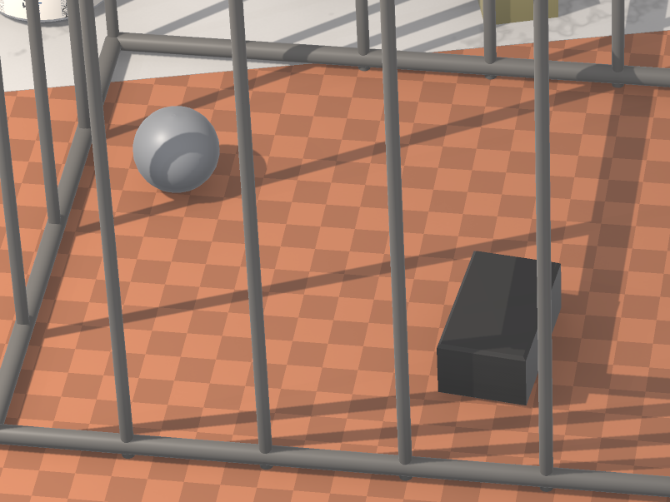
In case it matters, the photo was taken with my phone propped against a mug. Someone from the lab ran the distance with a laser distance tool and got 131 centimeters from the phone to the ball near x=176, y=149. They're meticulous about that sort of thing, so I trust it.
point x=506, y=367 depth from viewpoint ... 124 centimeters
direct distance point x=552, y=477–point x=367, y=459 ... 5 centimeters
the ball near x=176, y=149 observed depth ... 131 centimeters
